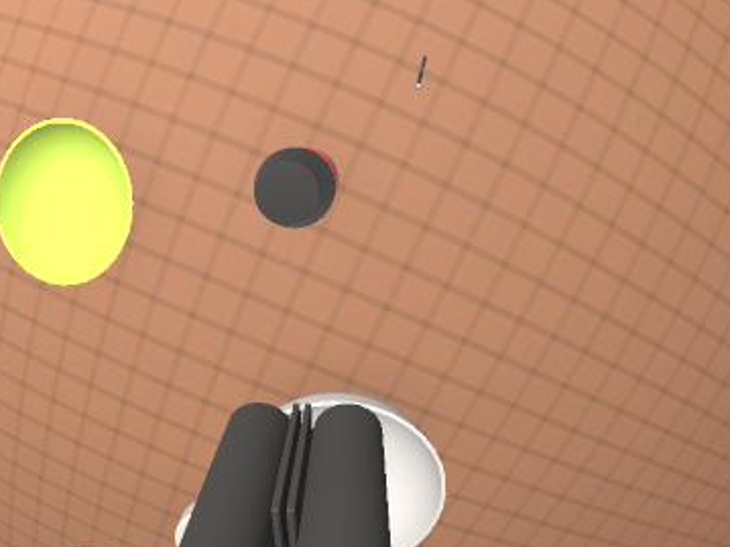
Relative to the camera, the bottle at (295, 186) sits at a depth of 9.3 inches.
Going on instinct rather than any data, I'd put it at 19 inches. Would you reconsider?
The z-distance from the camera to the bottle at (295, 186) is 9.3 inches.
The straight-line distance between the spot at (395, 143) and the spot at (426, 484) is 9.6 inches.
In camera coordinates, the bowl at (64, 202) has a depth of 13.2 inches.
